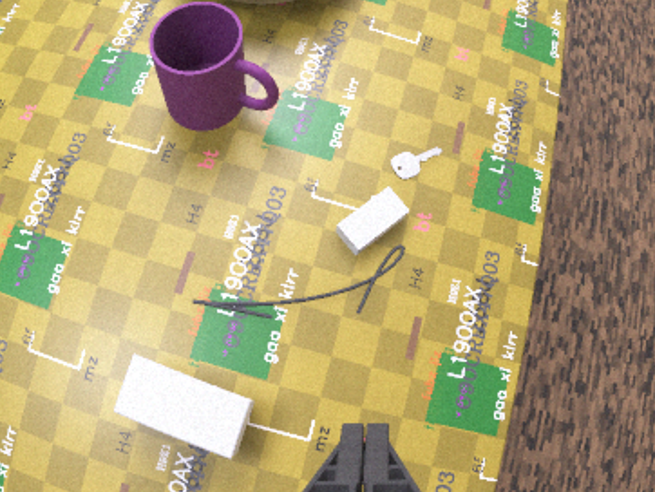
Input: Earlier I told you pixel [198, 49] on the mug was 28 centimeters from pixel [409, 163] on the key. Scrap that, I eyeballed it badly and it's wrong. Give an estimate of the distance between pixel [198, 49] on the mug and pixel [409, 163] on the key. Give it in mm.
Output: 214 mm
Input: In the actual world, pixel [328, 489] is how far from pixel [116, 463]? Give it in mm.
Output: 301 mm
